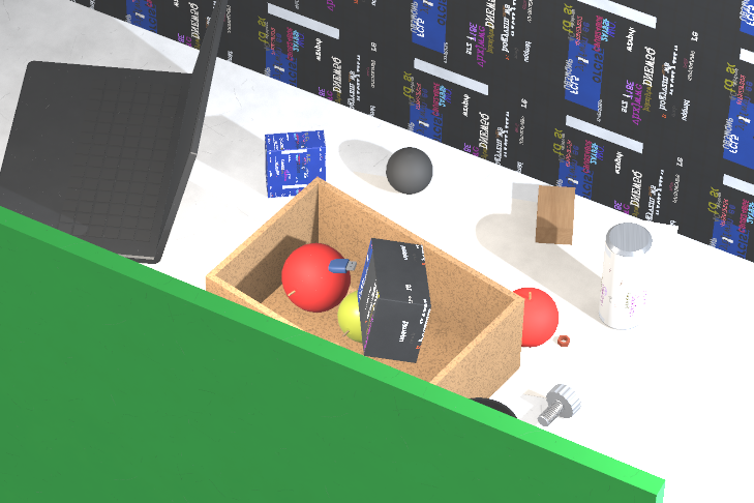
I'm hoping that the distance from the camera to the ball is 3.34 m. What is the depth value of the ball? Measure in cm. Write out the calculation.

Real size ≈ 5.6 cm
Endpoints: (386, 170), (432, 170)
Size in the image = 432 - 386 = 46 px
Focal length ≈ 3240 px
Distance from the camera = focal length × real size / size in the image = 3240 × 5.6 / 46 = 394.4 cm
